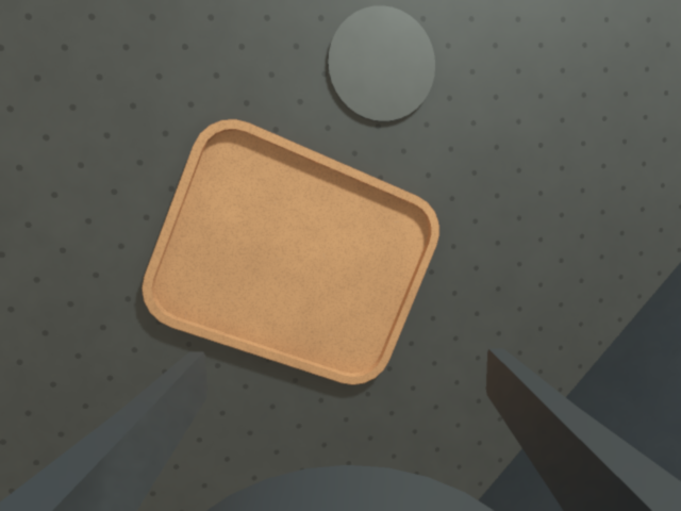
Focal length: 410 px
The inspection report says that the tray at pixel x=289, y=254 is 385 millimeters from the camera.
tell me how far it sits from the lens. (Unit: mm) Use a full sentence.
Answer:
The tray at pixel x=289, y=254 sits 385 millimeters from the camera.
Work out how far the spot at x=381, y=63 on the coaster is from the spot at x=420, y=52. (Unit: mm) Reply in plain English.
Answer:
Straight-line distance, the spot at x=381, y=63 on the coaster to the spot at x=420, y=52: 39 millimeters.
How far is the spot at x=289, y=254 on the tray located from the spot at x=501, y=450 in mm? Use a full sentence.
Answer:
The segment joining the spot at x=289, y=254 on the tray and the spot at x=501, y=450 has a length of 315 millimeters.
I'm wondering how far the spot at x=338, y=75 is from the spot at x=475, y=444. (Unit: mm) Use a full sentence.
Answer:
Measured in 3D, the distance from the spot at x=475, y=444 to the spot at x=338, y=75 is 400 millimeters.
